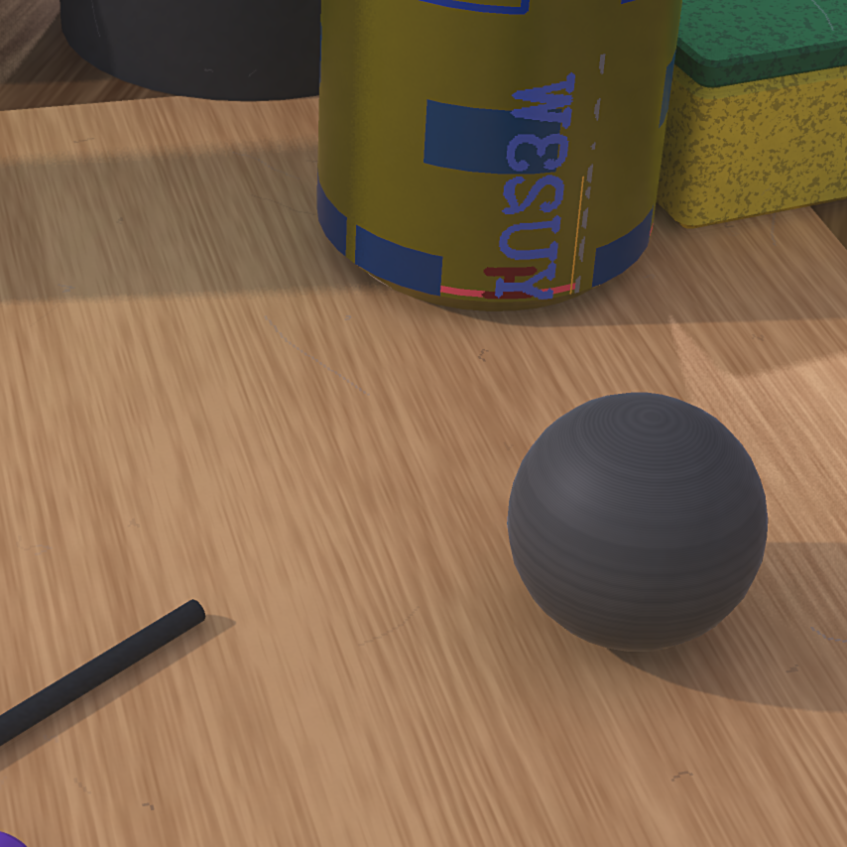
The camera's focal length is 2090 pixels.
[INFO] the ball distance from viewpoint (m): 0.303
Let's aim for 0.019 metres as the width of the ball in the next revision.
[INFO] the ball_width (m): 0.039
